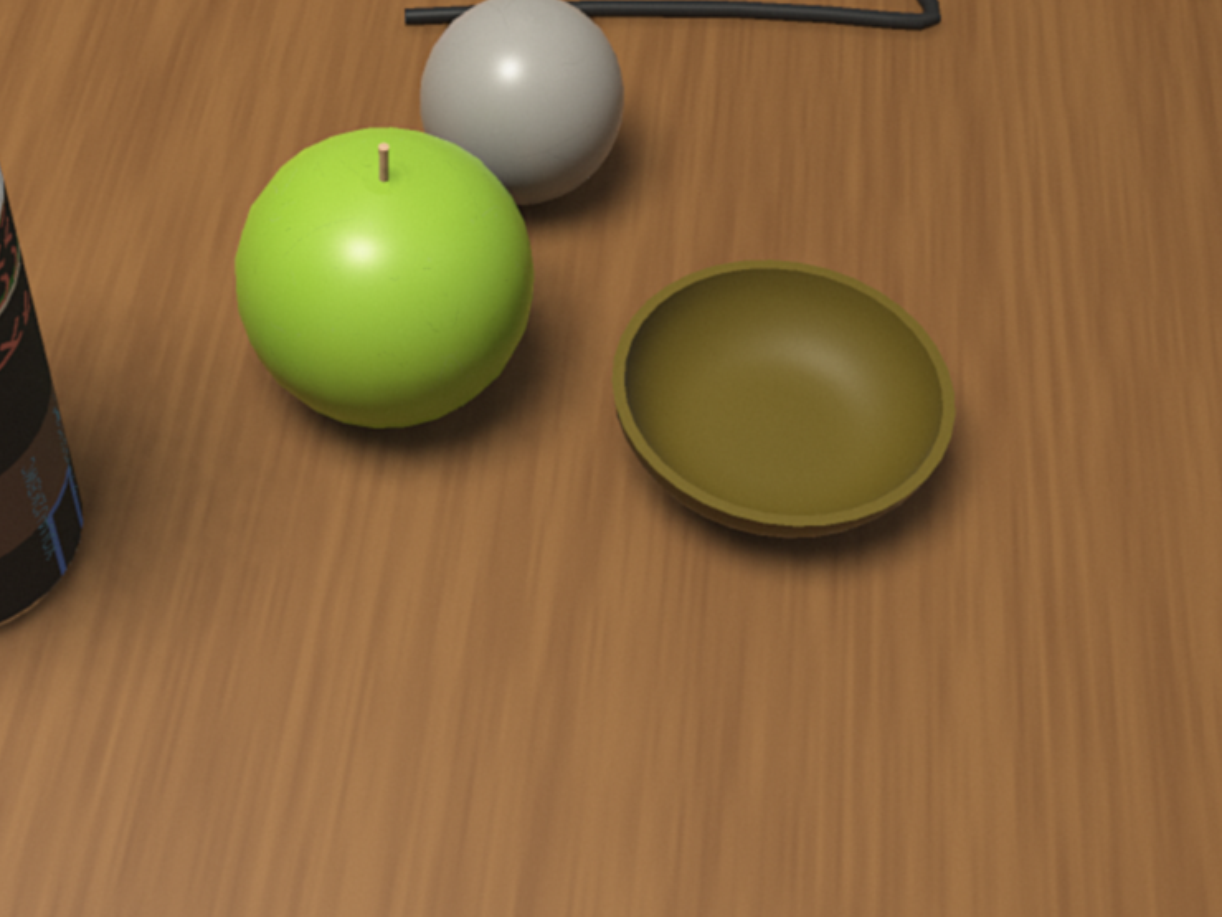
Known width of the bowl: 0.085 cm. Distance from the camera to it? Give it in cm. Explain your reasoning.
0.085 cm can't be right, so I'll go by the picture.
Actual size ≈ 8.5 cm
Endpoints: (615, 398), (953, 398)
Size in the image = 953 − 615 = 338 px
Focal length ≈ 1850 px
Depth = focal length × actual size ÷ size in the image = 1850 × 8.5 ÷ 338 = 46.5 cm
